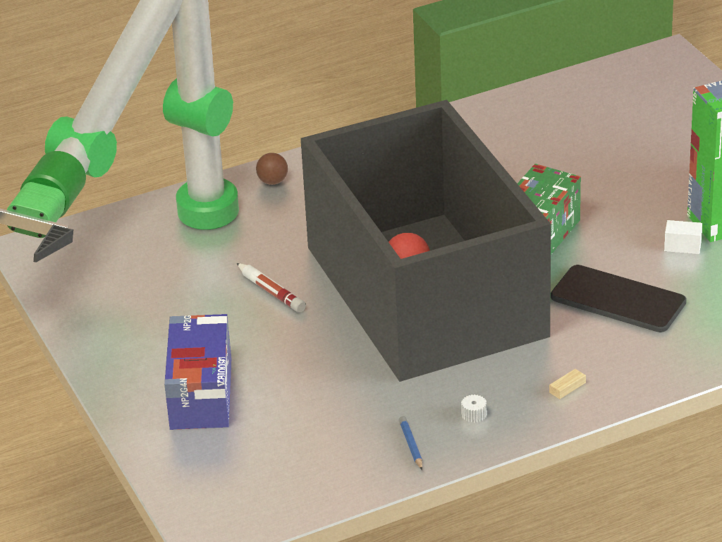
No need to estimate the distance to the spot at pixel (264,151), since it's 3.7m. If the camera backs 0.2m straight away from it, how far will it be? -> 3.9m.
